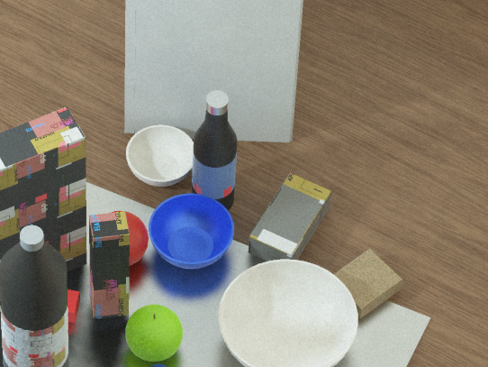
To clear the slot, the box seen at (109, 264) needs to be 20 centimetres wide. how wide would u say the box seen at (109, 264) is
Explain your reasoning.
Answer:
Distance from the camera ~ 418.4 cm
Edge pixels: (89, 265), (129, 265)
Apparent span = 129 - 89 = 40 px
Focal length ~ 3140 px
Real span = distance from the camera * apparent span / focal length = 418.4 * 40 / 3140 = 5.3 cm
